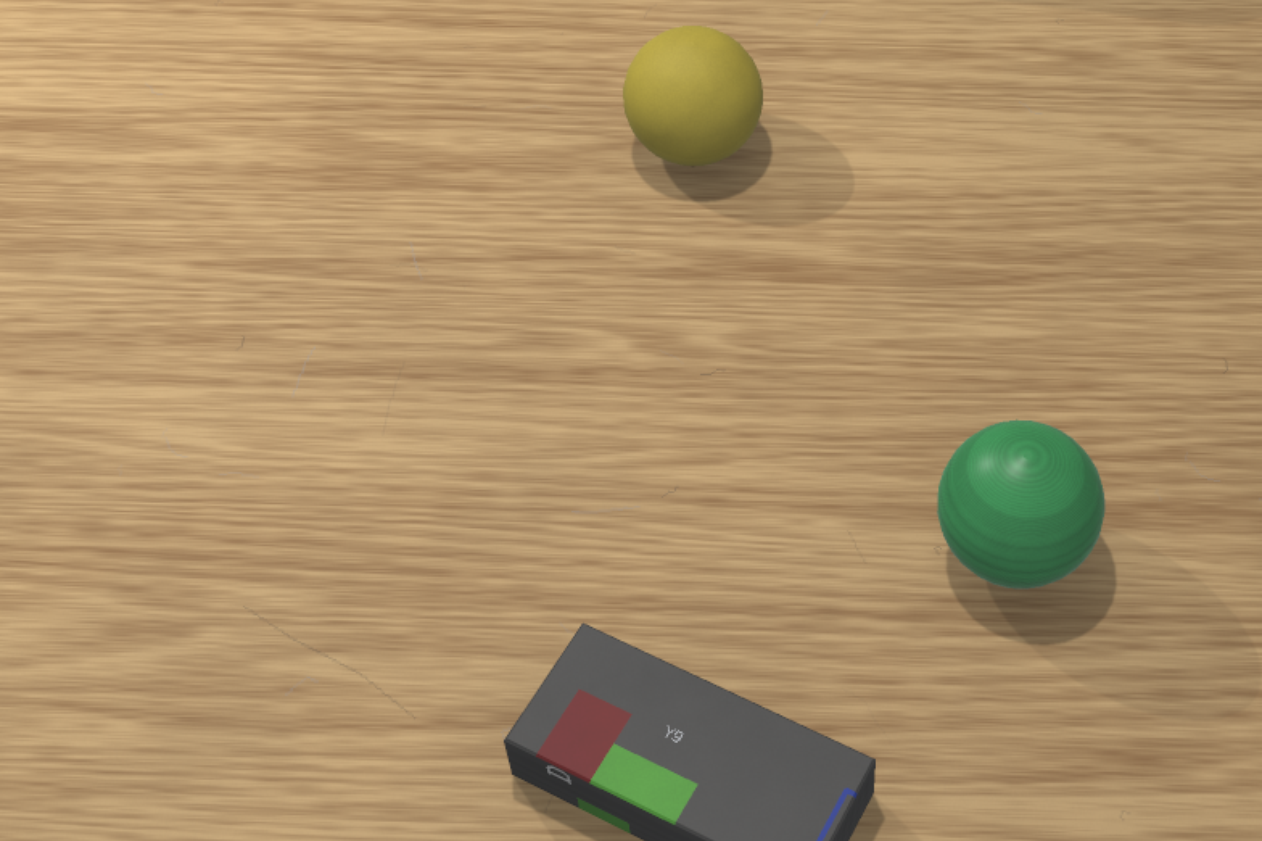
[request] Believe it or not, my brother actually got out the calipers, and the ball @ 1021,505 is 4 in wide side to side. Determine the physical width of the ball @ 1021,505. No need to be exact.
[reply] The width across the ball @ 1021,505 works out to 4 in.
